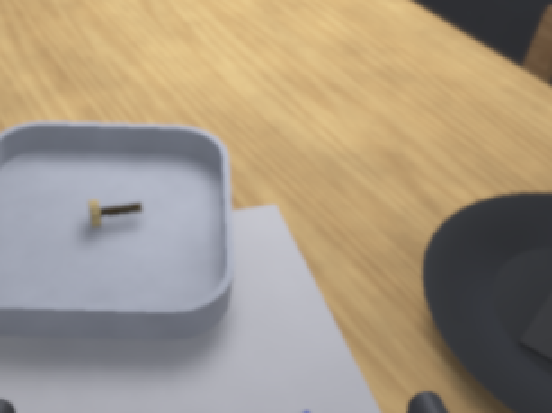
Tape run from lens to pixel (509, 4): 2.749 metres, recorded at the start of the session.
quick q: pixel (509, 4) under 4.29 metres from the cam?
yes

